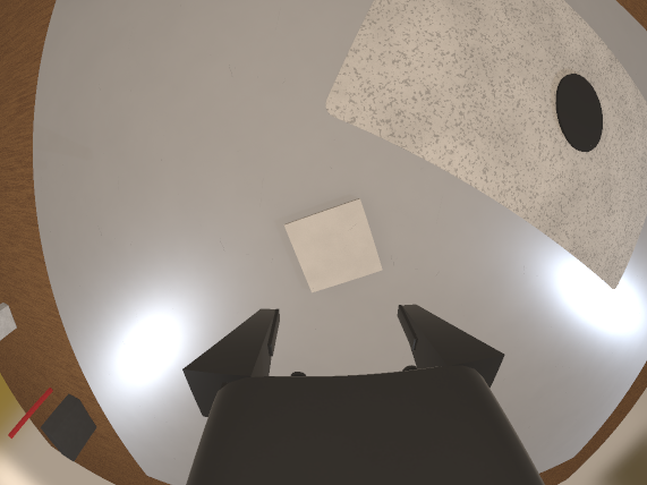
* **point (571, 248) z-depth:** 0.24 m
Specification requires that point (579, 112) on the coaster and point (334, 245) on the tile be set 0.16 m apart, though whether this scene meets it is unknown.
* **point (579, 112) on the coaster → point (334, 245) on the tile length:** 0.31 m
